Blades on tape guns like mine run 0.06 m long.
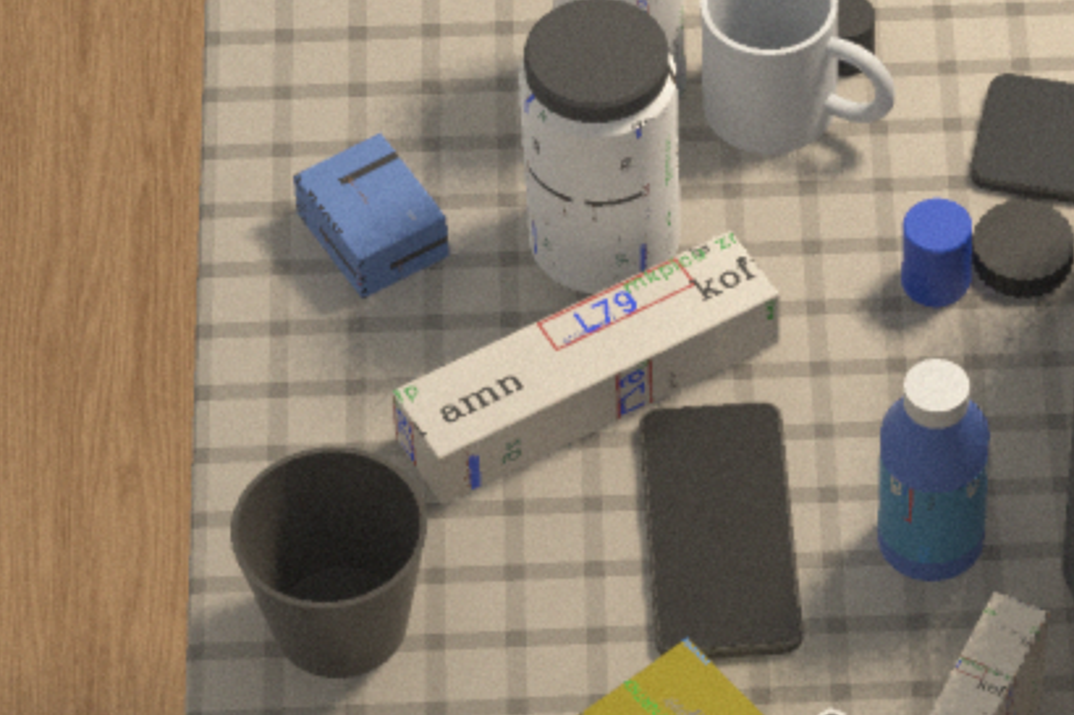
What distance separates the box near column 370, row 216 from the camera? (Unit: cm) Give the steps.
Real span ≈ 5.7 cm
Opposite edges: (325, 251), (417, 181)
Span in pixels = √((417 - 325)² + (251 - 181)²) = 116 px
Focal length ≈ 5110 px
Depth = focal length × real span / span in pixels = 5110 × 5.7 / 116 = 251.1 cm
